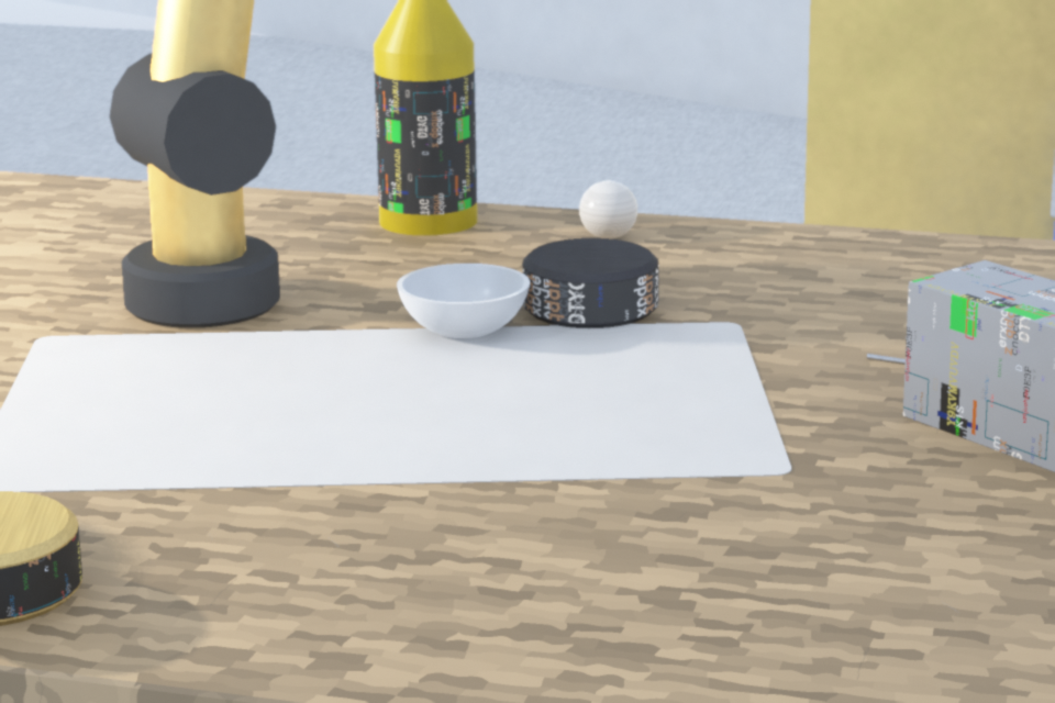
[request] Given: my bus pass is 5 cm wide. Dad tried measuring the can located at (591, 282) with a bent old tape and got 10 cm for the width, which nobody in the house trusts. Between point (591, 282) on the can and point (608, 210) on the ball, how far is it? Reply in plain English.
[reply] I'd say 18 cm.
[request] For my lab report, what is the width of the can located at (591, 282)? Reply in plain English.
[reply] It measures about 8 cm.
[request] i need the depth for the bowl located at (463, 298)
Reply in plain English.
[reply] The bowl located at (463, 298) sits about 149 cm away.
